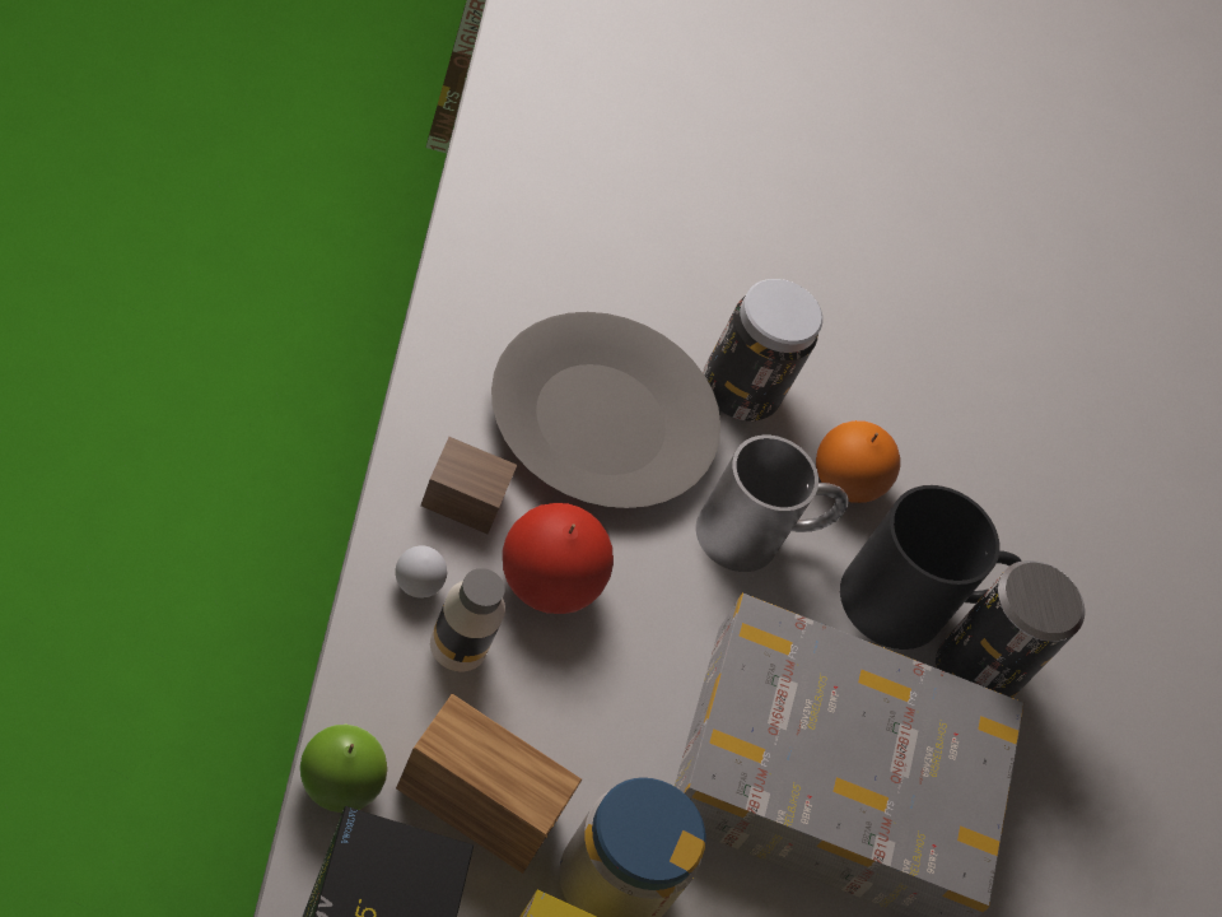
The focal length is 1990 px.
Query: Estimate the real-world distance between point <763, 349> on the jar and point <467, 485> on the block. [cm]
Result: approximately 26 centimeters
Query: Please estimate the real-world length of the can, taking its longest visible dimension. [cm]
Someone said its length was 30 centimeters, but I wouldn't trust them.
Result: approximately 10 centimeters
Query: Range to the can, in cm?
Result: approximately 142 centimeters
